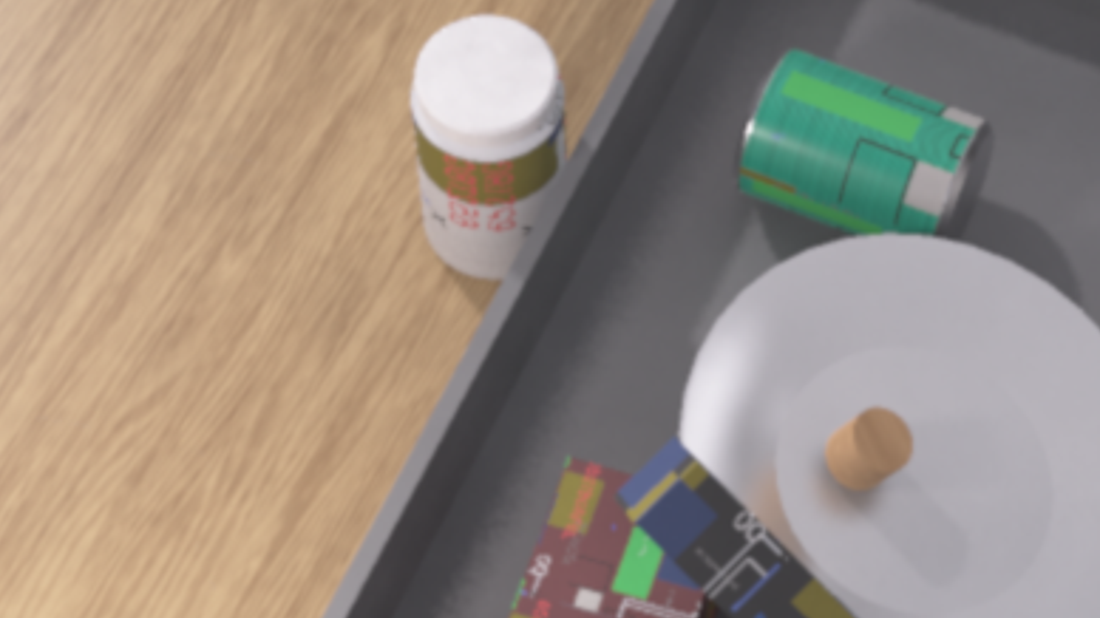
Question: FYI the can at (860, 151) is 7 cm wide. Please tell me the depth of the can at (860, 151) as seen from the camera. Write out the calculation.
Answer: Physical span ≈ 7.0 cm (your figure)
Edge pixels: (836, 225), (888, 87)
Apparent span = √((888 − 836)² + (225 − 87)²) = 147 px
Focal length ≈ 4070 px
Depth = focal length × physical span / apparent span = 4070 × 7.0 / 147 = 193.8 cm
